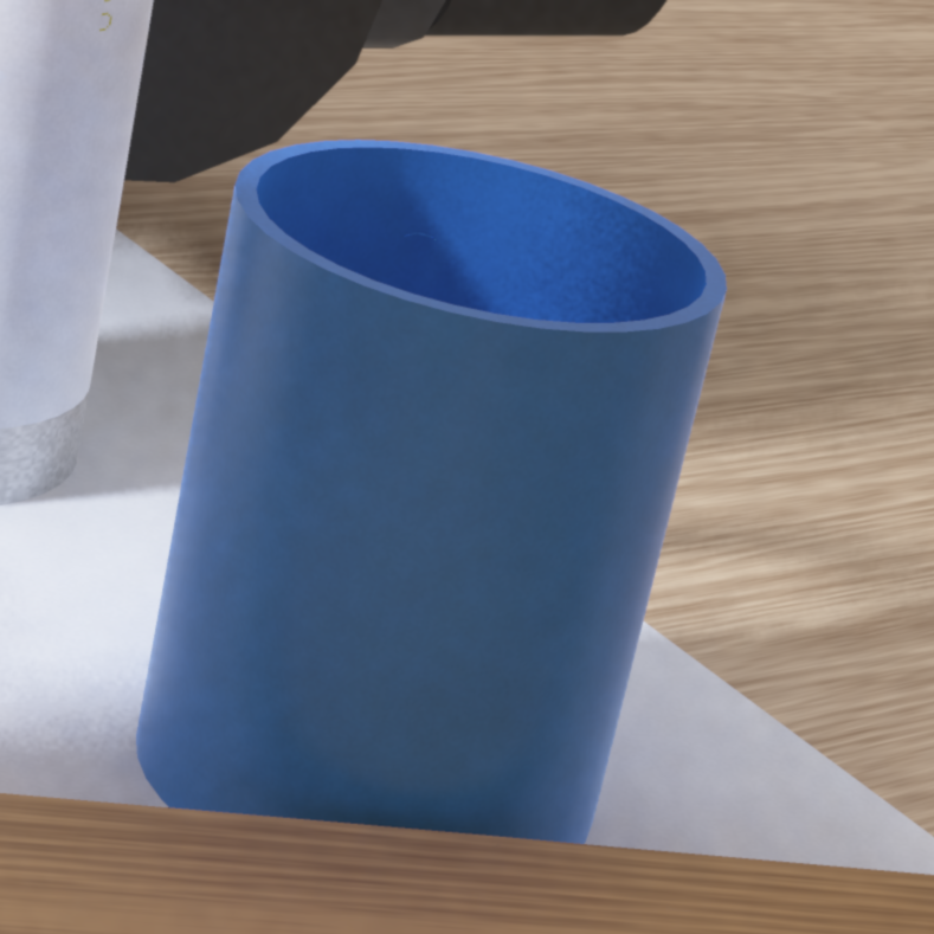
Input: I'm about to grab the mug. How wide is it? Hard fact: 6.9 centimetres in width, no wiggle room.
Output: 6.9 centimetres
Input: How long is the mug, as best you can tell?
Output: approx. 10.5 centimetres
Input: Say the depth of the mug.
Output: approx. 41.6 centimetres
